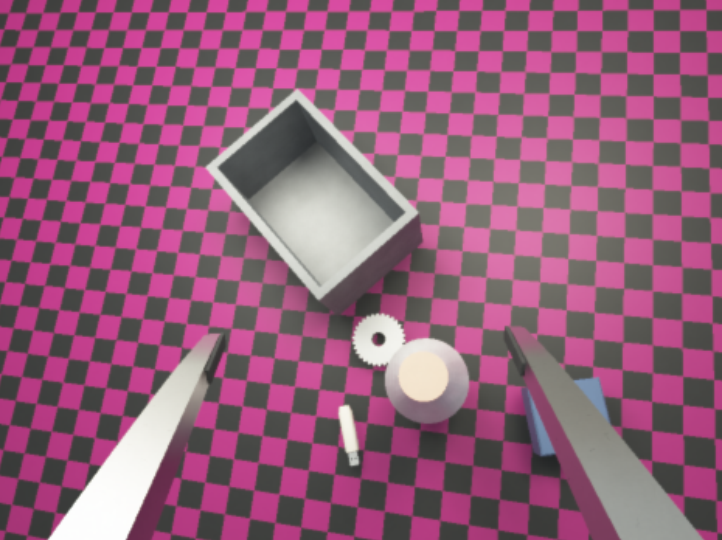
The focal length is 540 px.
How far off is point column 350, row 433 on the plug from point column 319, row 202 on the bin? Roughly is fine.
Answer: approx 24 cm
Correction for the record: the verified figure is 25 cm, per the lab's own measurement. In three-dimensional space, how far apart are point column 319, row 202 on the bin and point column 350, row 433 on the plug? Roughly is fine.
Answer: It comes to 25 cm.
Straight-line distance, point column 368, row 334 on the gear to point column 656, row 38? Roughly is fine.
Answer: I get 45 cm.
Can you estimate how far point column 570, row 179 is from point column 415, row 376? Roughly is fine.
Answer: It comes to 33 cm.
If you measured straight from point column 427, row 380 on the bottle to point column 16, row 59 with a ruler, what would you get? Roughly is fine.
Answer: 72 cm
